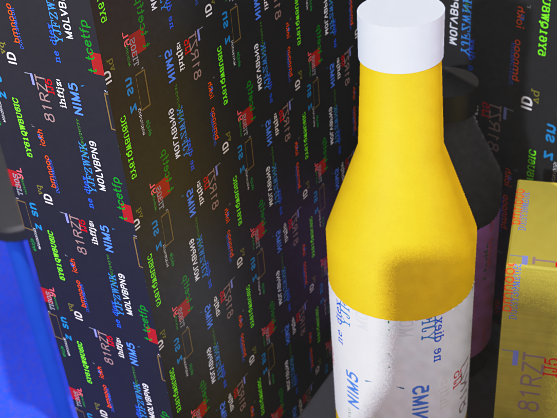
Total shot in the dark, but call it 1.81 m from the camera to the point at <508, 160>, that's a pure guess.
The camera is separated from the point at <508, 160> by 0.46 m.
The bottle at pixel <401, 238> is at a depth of 0.34 m.
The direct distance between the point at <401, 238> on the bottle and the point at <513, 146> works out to 0.14 m.
